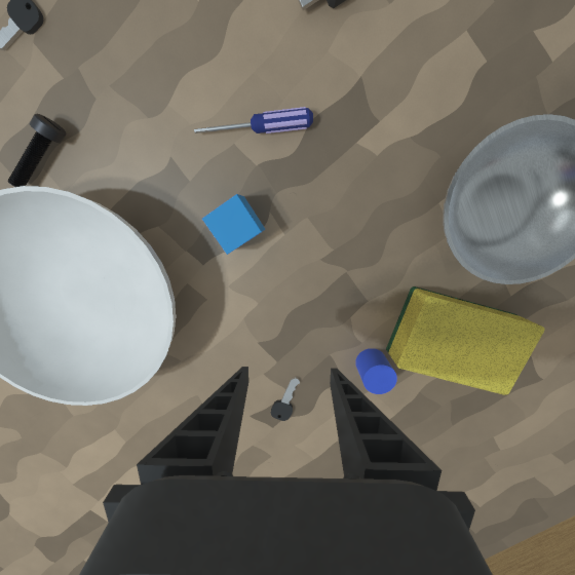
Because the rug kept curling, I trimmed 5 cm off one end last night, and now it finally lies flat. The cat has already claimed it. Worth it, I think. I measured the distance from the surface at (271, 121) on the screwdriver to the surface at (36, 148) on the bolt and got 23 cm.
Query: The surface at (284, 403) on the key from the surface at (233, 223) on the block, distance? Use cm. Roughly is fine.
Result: 23 cm
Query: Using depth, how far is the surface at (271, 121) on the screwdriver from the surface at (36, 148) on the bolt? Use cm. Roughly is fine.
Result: 23 cm
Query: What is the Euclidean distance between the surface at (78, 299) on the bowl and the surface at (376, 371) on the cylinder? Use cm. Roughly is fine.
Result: 35 cm
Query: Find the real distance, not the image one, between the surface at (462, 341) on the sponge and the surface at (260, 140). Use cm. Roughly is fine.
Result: 29 cm
